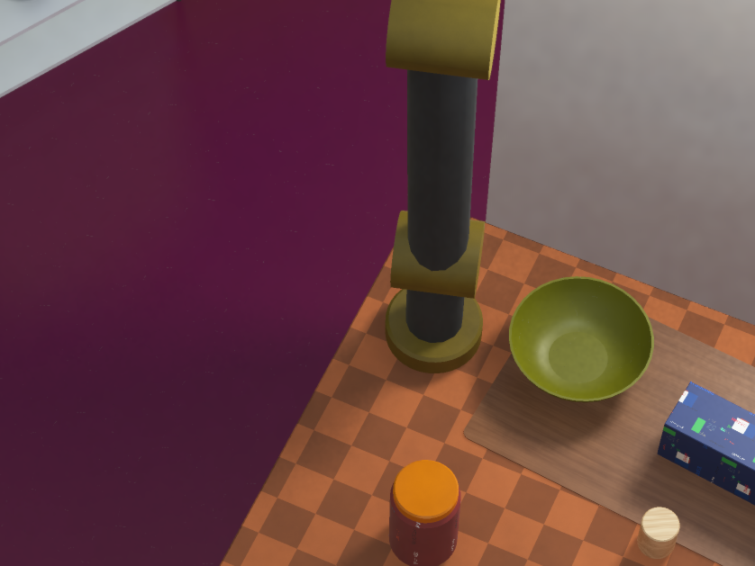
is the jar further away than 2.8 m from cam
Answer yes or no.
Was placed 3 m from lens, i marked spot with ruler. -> Yes.
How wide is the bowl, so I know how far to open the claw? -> Roughly 0.22 m.
